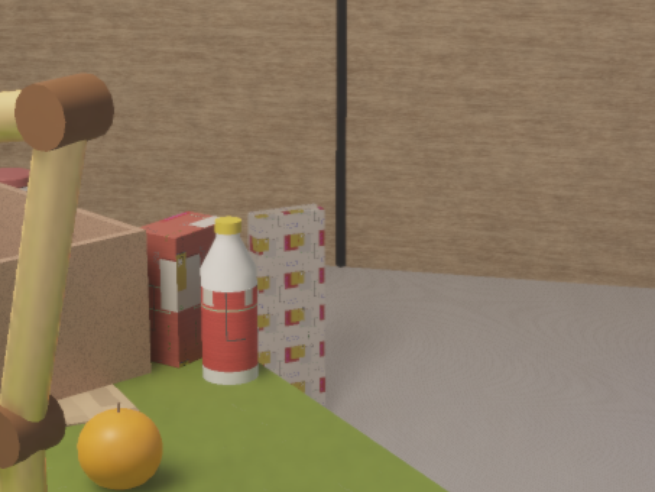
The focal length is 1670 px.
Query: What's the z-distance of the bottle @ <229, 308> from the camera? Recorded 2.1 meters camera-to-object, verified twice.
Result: It's 2.1 meters.
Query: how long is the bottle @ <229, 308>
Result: 0.21 meters end to end.
